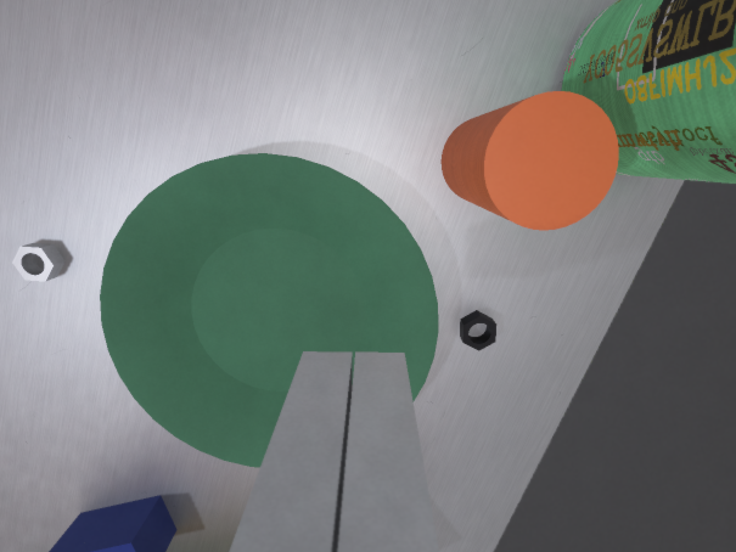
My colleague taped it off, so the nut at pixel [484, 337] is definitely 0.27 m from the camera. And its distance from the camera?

0.27 m

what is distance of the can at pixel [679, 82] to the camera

approx. 0.144 m

